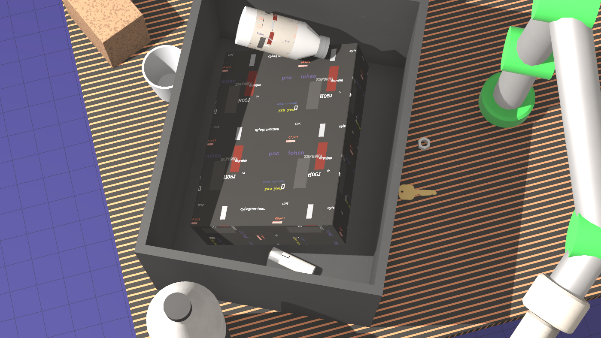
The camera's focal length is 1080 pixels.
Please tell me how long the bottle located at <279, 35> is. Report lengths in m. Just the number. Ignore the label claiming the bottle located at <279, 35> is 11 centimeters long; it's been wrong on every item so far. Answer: 0.12
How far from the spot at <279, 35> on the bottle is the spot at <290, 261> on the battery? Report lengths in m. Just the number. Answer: 0.31
